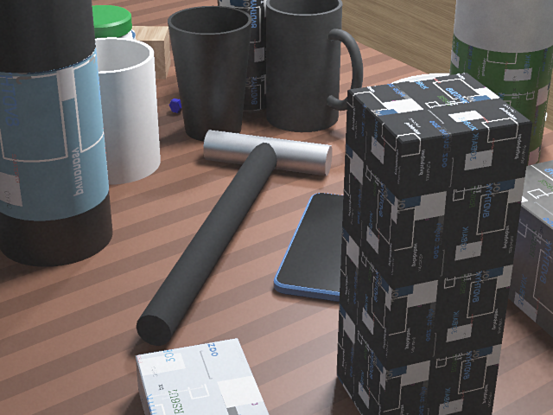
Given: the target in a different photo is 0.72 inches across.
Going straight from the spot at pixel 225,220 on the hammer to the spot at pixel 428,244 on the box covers 10.6 inches.
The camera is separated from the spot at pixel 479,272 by 21.9 inches.
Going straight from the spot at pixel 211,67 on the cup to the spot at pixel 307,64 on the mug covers 3.6 inches.
